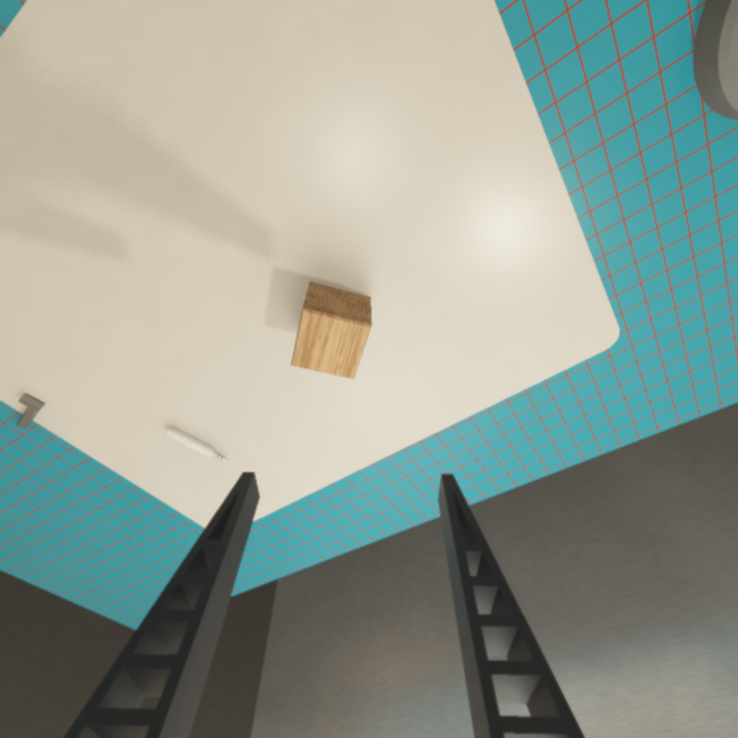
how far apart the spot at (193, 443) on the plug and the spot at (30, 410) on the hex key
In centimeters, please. 12.5 centimeters
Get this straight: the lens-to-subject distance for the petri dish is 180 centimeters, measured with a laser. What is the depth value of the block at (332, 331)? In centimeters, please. 24 centimeters
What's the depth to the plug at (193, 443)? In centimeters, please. 33.9 centimeters
